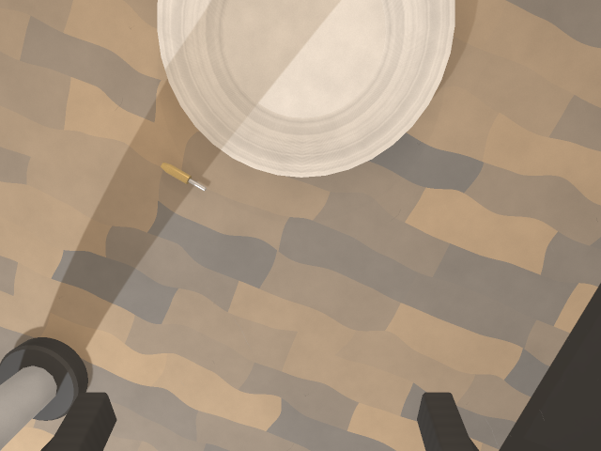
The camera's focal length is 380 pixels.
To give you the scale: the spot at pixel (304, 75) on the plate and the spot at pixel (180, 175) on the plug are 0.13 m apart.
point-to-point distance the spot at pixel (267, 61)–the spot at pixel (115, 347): 0.3 m
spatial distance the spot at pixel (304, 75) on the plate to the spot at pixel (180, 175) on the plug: 0.13 m
